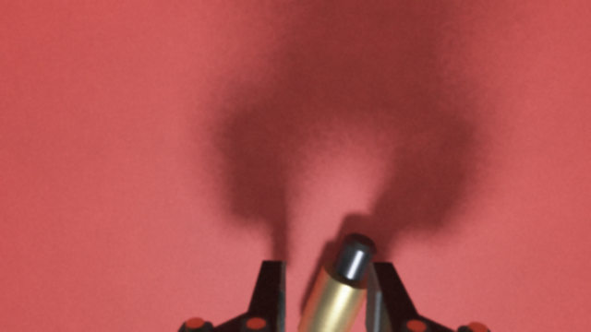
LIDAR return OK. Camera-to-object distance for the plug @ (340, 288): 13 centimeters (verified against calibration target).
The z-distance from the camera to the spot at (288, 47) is 12.7 centimeters.
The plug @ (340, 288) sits 13 centimeters from the camera.
